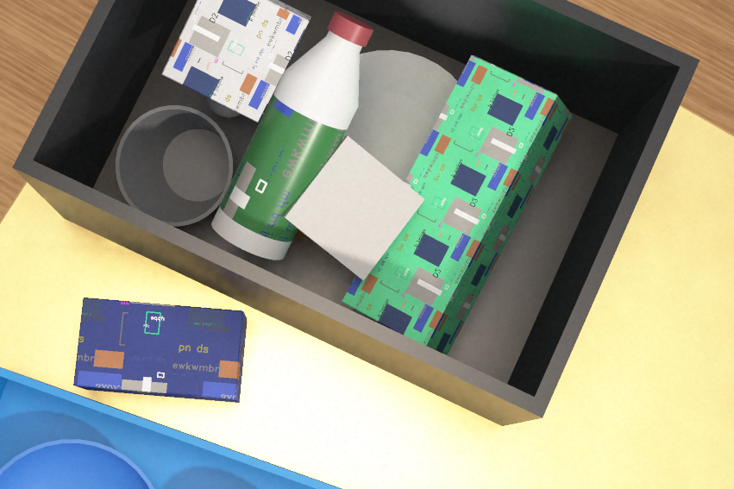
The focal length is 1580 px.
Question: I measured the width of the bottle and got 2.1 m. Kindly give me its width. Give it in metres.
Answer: It looks closer to 0.06 m, so I'd double-check that 2.1 m.

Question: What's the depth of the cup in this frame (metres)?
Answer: 1.25 m.

